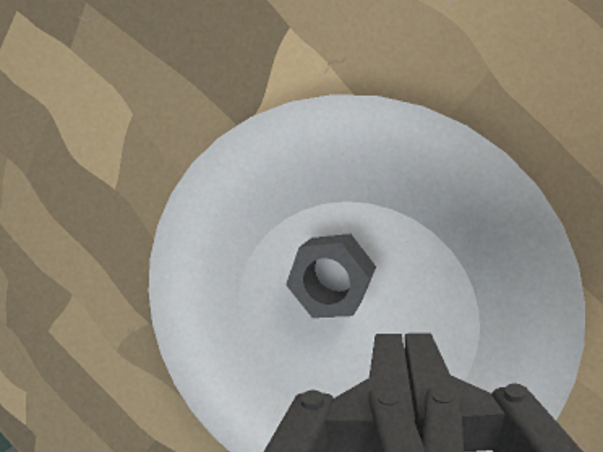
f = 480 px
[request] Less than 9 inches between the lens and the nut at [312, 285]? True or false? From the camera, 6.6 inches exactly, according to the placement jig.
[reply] true
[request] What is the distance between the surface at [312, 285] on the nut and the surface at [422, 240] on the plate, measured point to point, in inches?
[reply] 1.6 inches
